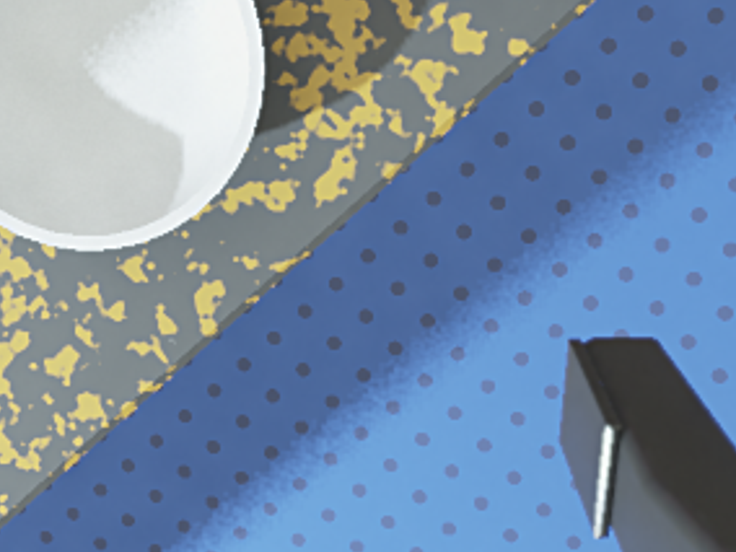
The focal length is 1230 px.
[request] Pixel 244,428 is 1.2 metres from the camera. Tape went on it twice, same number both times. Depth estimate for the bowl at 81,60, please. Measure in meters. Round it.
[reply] 0.27 metres.
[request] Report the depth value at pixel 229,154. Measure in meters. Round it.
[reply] 0.25 metres.
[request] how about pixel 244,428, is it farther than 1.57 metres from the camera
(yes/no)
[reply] No.
